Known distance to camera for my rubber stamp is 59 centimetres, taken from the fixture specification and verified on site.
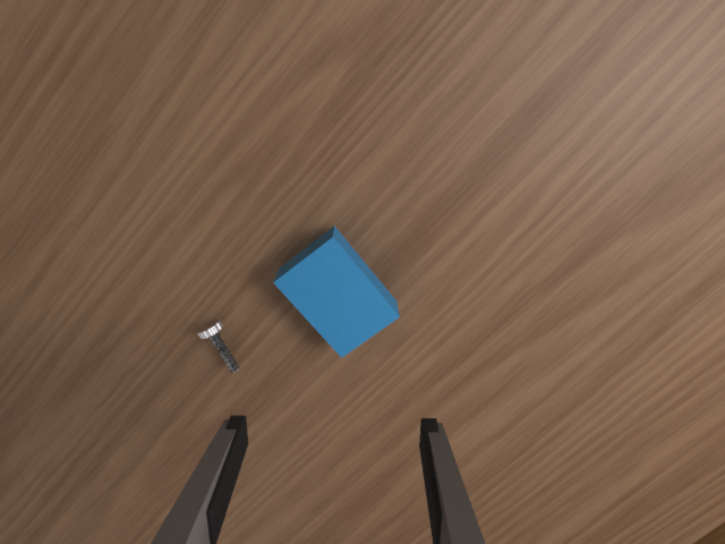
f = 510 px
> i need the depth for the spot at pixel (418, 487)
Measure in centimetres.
34.3 centimeters or so.
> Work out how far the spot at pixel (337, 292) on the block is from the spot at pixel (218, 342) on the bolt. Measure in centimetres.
Approximately 7.8 centimeters.
